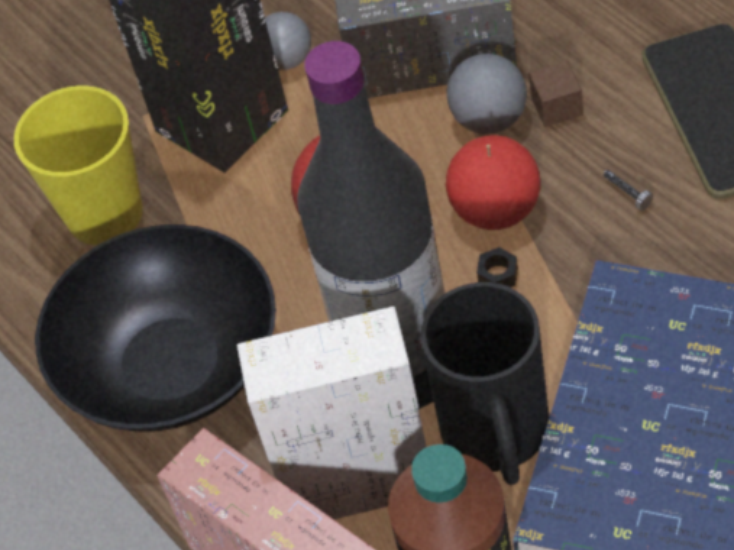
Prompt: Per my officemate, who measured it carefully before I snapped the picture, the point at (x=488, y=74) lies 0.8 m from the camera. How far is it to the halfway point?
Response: That comes to 0.4 m.

